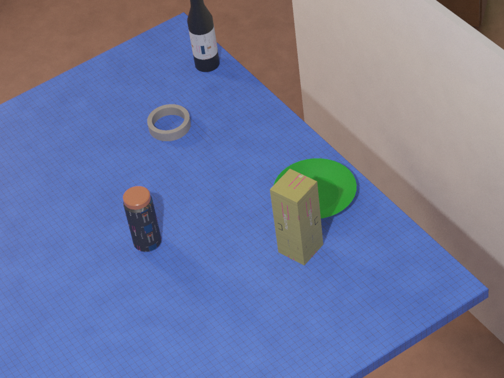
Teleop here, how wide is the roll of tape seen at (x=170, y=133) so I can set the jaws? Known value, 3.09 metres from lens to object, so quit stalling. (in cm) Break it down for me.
Distance from the camera = 309.0 cm (from the question)
Opposite edges: (148, 126), (189, 118)
Size in the image = √((189 − 148)² + (126 − 118)²) = 42 px
Focal length ≈ 1310 px
True size = distance from the camera × size in the image ÷ focal length = 309.0 × 42 ÷ 1310 = 9.9 cm
